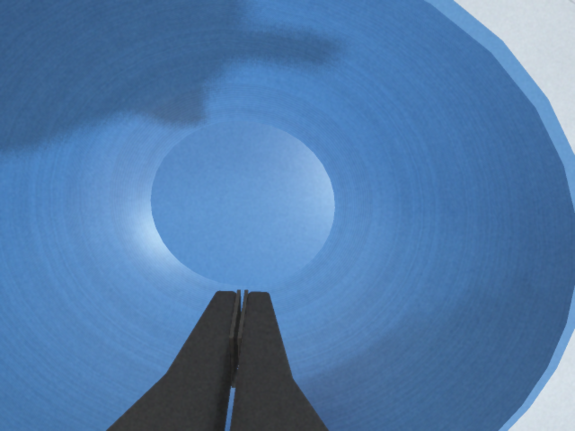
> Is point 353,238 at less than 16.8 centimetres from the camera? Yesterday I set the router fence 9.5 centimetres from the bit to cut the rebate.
No.
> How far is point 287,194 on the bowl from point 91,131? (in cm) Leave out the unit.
8.1
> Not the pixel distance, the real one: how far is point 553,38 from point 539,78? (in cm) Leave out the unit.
1.5
